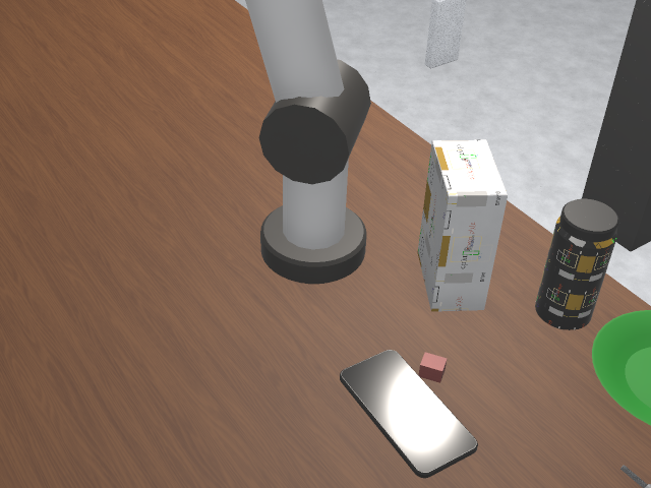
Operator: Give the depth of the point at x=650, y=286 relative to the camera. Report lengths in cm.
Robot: 223.2 cm
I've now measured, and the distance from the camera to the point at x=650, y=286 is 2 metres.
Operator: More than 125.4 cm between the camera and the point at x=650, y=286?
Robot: Yes
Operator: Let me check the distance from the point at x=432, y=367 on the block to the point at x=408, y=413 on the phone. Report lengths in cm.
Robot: 5.5 cm
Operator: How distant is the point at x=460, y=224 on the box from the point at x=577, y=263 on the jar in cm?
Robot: 11.8 cm
